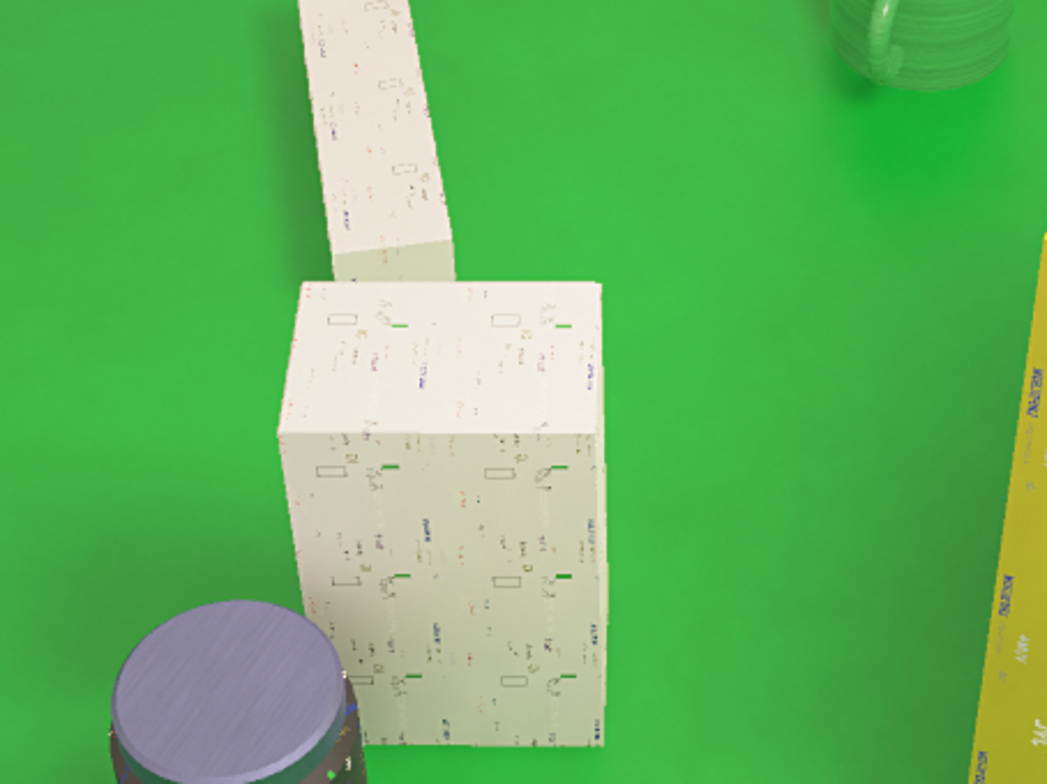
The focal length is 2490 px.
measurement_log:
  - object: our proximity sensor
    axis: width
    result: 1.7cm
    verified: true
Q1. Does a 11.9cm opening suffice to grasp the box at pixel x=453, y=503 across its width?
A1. Yes.

